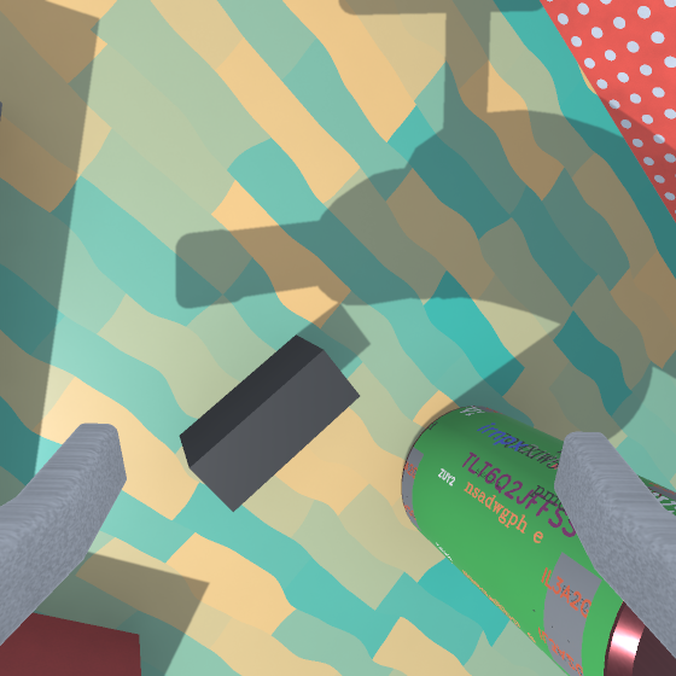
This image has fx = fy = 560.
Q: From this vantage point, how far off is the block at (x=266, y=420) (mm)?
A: 190
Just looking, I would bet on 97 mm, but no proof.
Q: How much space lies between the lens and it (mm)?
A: 190
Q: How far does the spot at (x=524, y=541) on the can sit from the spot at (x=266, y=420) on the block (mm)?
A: 91
